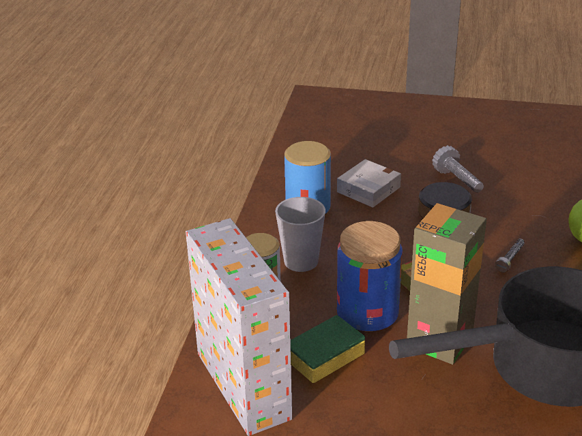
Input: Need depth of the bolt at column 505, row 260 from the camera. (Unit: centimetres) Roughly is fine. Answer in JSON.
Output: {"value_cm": 143}
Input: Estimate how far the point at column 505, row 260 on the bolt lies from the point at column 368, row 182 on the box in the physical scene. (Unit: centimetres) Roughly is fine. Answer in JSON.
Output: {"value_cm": 28}
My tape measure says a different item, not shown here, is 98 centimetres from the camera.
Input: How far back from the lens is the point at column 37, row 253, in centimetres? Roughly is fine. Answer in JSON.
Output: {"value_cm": 268}
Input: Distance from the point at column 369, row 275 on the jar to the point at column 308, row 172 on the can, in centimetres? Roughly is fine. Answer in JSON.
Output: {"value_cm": 29}
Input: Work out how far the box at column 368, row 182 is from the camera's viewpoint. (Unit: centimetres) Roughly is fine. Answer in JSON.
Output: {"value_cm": 160}
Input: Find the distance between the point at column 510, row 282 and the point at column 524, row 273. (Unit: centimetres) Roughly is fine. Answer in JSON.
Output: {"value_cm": 3}
